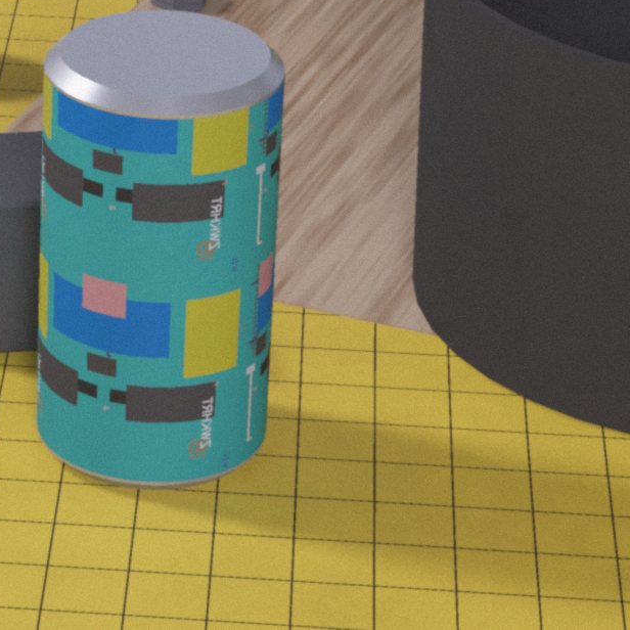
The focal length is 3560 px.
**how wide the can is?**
65 millimetres

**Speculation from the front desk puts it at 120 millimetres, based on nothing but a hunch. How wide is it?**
65 millimetres

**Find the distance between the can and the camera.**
963 millimetres

